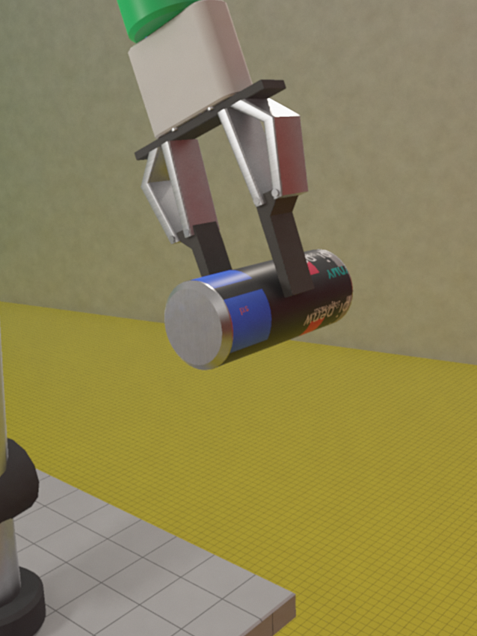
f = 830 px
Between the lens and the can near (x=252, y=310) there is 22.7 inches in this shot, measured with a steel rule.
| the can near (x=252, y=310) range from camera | 22.7 inches. |
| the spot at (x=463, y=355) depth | 181.9 inches. |
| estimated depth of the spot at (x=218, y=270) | 25.8 inches. |
